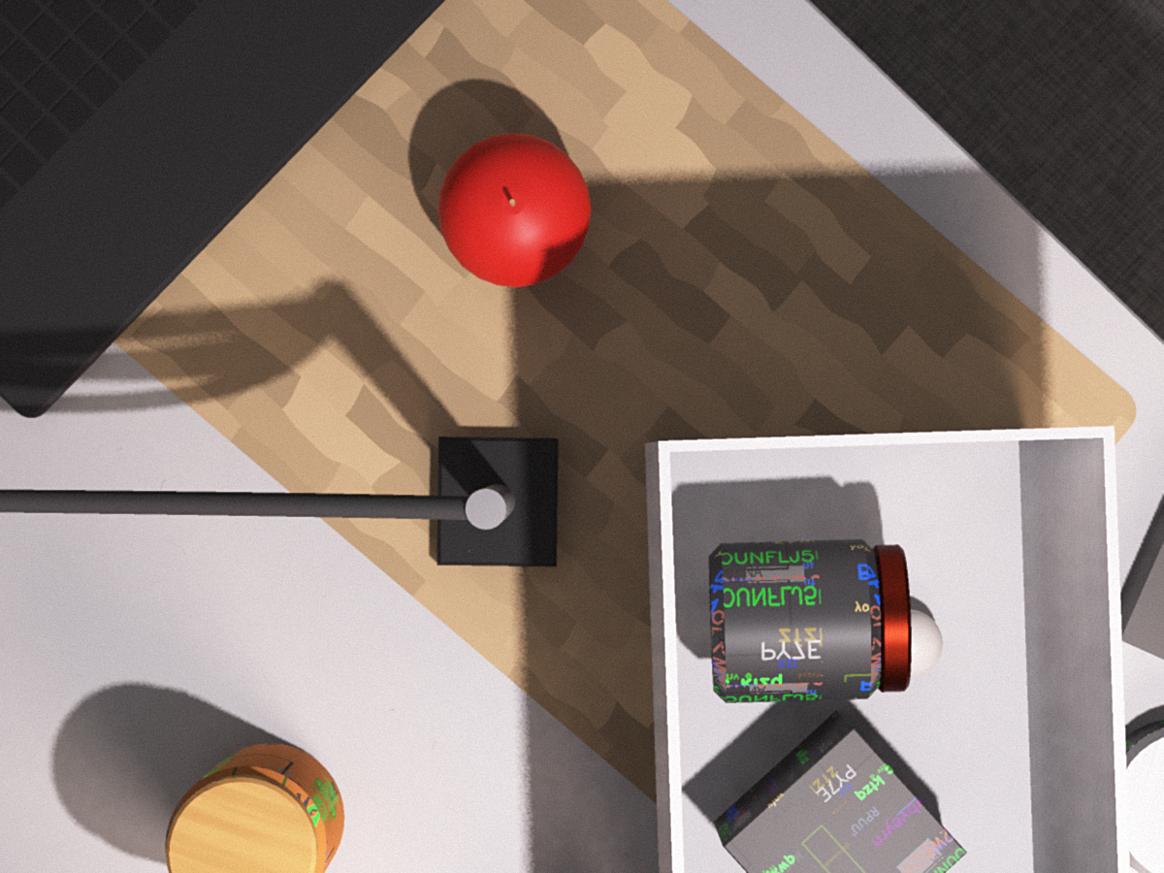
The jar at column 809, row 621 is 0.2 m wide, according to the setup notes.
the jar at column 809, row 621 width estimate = 0.2 m
